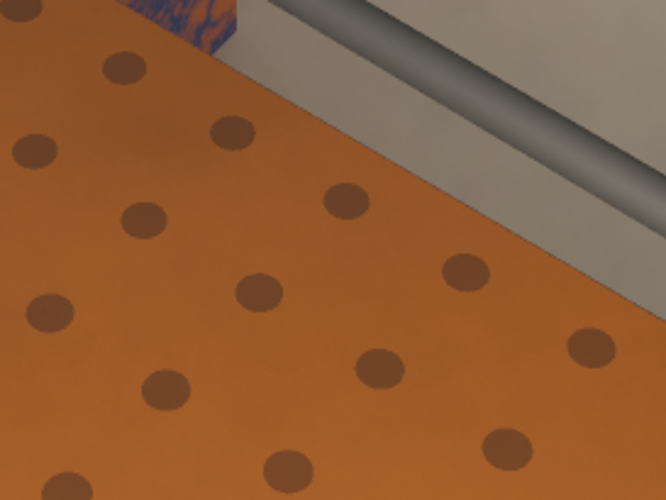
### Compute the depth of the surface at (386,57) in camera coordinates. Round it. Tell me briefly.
Estimated at 18 inches.

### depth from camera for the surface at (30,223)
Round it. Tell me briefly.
Roughly 28 inches.

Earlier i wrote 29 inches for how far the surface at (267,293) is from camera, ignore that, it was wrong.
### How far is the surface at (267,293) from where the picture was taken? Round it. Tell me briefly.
27 inches, roughly.

